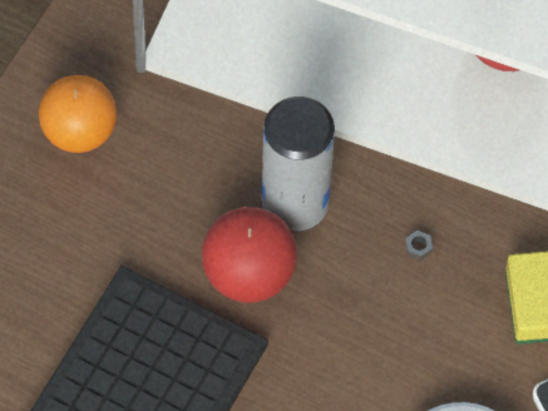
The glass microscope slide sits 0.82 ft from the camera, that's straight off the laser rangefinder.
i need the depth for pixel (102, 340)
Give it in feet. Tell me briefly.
Relative to the camera, pixel (102, 340) sits at a depth of 7.2 ft.
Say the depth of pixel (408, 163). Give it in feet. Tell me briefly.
The camera sees pixel (408, 163) at a depth of 7.5 ft.
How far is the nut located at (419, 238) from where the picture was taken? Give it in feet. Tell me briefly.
The depth of the nut located at (419, 238) is 7.4 ft.
